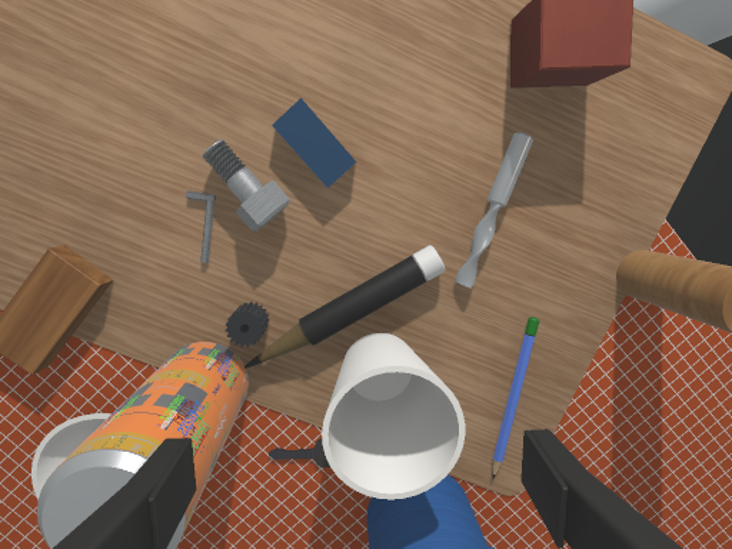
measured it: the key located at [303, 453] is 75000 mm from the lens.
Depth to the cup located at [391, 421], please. 286 mm
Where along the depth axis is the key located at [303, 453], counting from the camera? That 75000 mm doesn't fit this picture. I'd estimate 315 mm.
